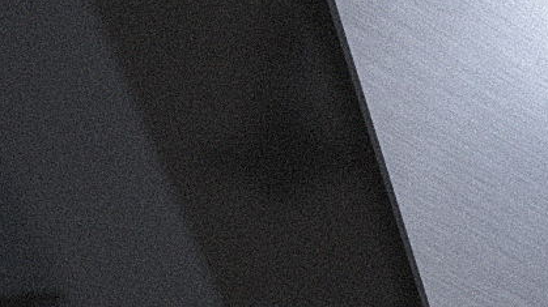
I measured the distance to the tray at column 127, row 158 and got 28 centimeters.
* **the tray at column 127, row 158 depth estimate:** 28 centimeters.
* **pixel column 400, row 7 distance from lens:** 26 centimeters.
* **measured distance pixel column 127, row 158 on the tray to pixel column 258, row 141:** 7.9 centimeters.
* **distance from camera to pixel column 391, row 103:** 27.2 centimeters.
